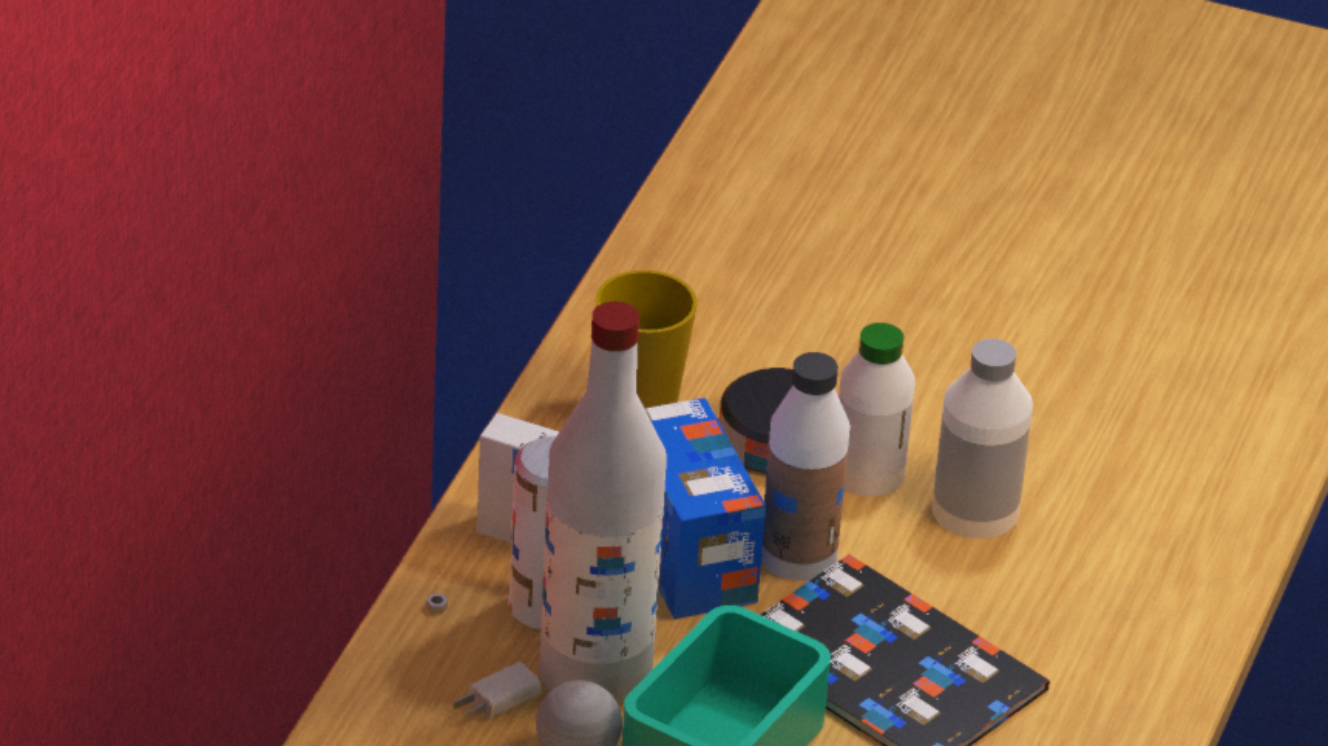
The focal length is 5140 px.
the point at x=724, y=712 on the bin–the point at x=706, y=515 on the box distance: 13 centimeters
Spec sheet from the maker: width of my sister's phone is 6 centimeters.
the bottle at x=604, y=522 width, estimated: 7 centimeters
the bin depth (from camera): 341 centimeters
